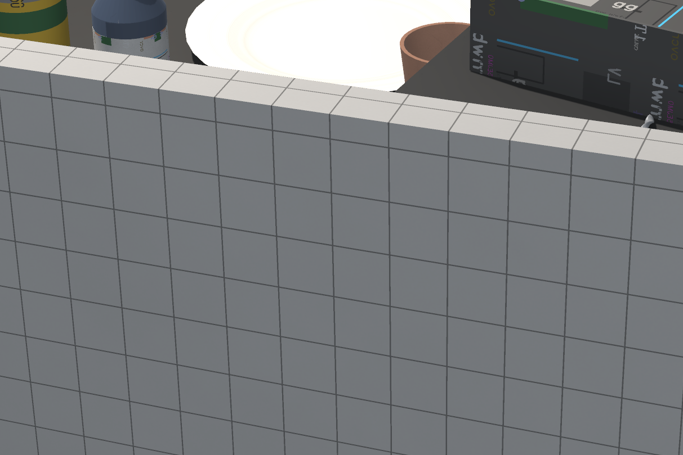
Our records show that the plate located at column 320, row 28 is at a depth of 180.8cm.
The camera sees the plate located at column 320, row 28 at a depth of 180.8cm.
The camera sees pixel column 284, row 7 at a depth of 184.4cm.
